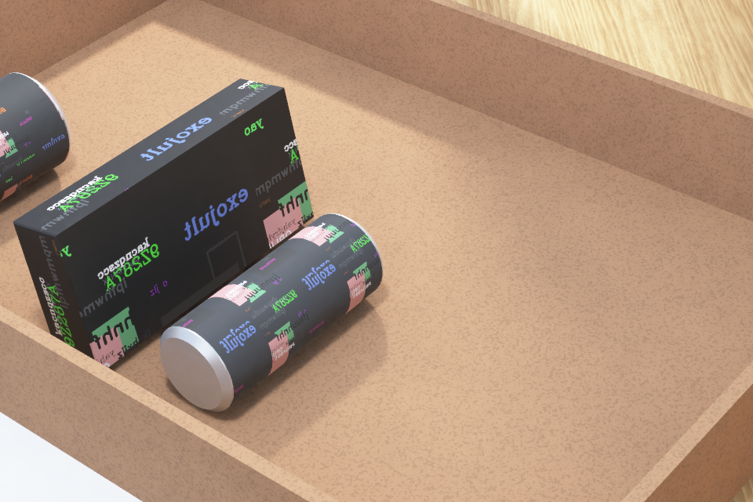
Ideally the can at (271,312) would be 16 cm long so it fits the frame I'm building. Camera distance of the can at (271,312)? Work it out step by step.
Actual span: about 13.9 cm
Endpoints: (174, 385), (371, 237)
Span in the image = sqrt((371 - 174)^2 + (385 - 237)^2) = 246 px
Focal length: about 1670 px
Distance from the camera = focal length * actual span / span in the image = 1670 * 13.9 / 246 = 94.4 cm
